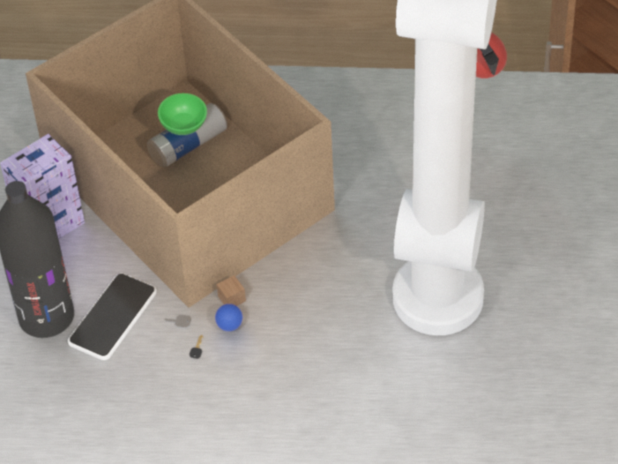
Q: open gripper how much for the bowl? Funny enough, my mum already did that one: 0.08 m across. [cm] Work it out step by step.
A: Actual size = 8.0 cm (your figure)
Answer: 8.0 cm
